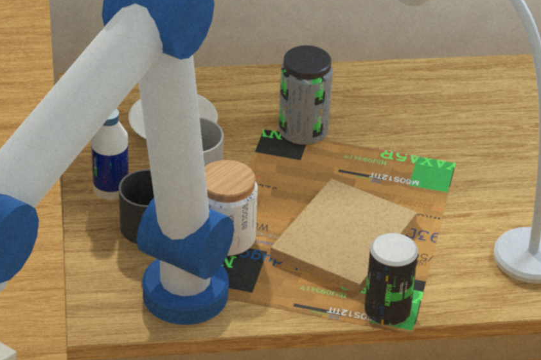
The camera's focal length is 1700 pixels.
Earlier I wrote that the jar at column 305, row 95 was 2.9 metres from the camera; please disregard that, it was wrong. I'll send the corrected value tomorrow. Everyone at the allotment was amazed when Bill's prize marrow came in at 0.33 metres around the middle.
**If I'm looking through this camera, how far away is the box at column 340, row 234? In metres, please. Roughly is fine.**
2.5 metres

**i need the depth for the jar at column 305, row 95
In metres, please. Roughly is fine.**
2.6 metres

